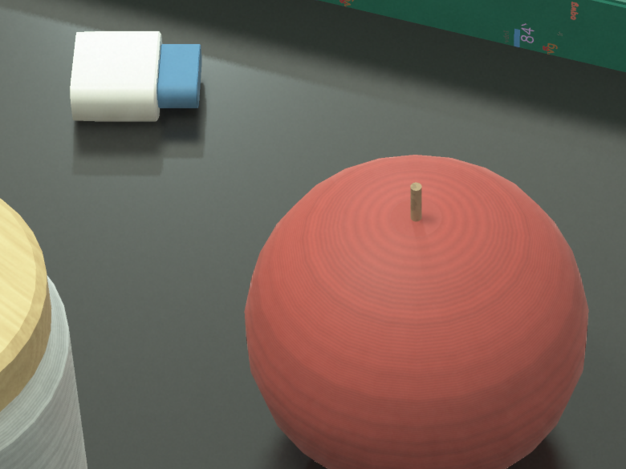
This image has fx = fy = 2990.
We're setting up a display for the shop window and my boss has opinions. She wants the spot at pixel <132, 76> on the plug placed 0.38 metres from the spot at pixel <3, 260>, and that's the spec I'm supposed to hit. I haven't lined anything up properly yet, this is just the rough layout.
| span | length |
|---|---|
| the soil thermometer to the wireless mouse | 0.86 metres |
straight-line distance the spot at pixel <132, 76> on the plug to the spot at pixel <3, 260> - 0.186 metres.
